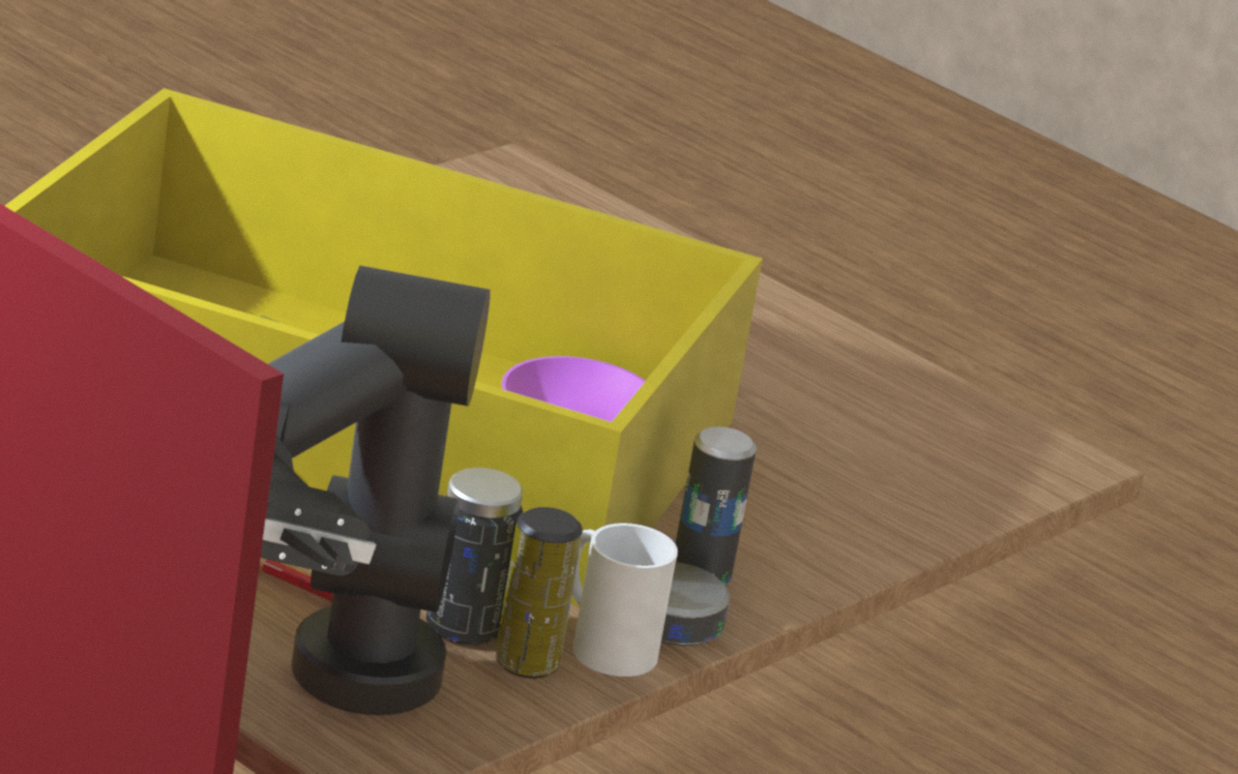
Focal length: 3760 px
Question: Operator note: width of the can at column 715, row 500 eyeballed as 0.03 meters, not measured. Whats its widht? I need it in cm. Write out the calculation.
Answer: Distance from the camera ~ 317.7 cm
Edges: (684, 498), (744, 509)
Size in the image = sqrt((744 - 684)**2 + (509 - 498)**2) = 61 px
Real size = distance from the camera * size in the image / focal length = 317.7 * 61 / 3760 = 5.2 cm
